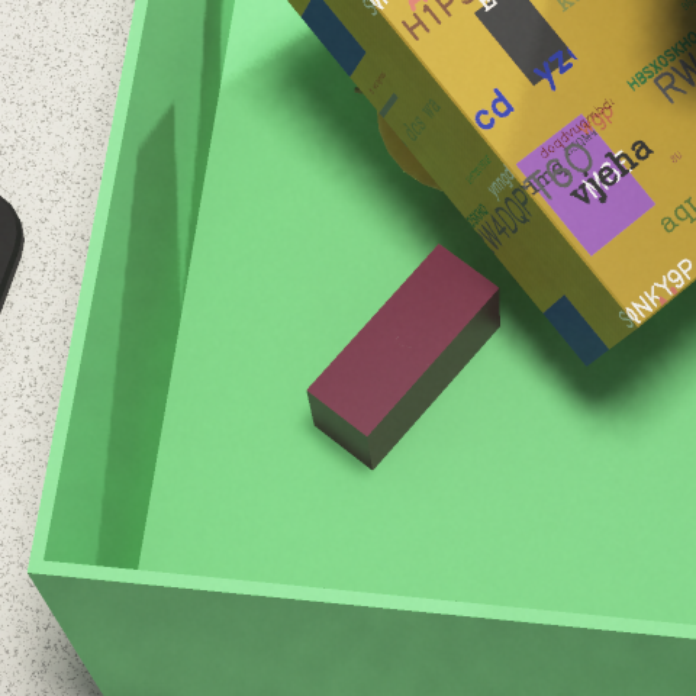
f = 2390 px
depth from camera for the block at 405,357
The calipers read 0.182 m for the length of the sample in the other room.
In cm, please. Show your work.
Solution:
True span ≈ 9.4 cm
Edges: (332, 438), (478, 273)
Span in the image = √((478 - 332)² + (438 - 273)²) = 220 px
Distance from the camera = focal length · true span / span in the image = 2390 · 9.4 / 220 = 102.1 cm
